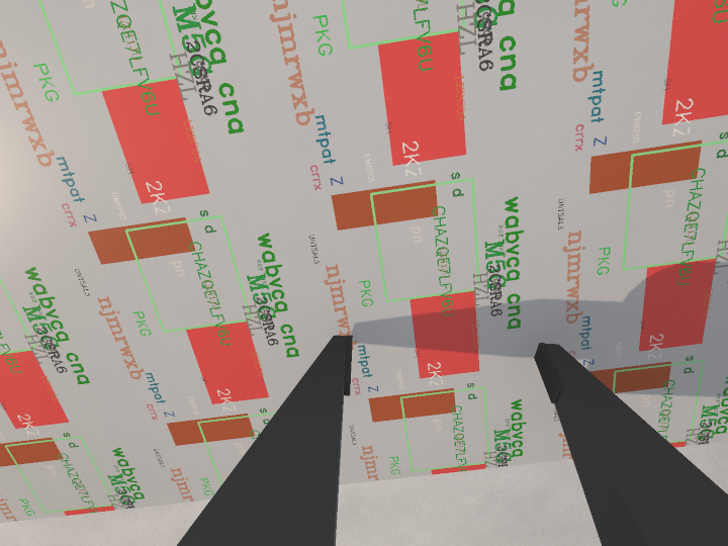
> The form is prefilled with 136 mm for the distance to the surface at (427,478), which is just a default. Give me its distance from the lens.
About 154 mm
